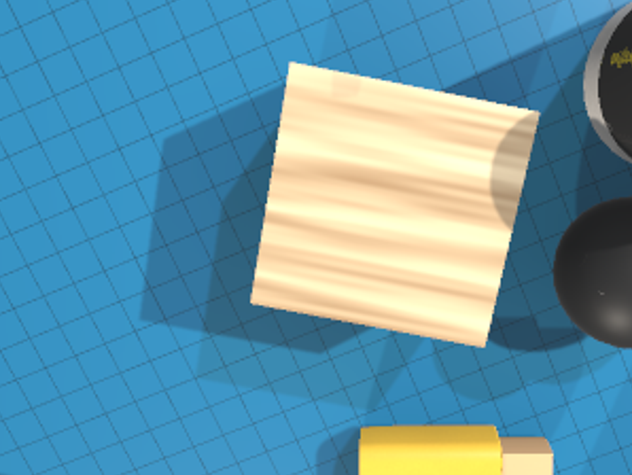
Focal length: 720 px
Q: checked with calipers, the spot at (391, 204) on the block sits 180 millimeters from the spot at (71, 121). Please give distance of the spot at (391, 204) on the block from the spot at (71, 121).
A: 180 millimeters
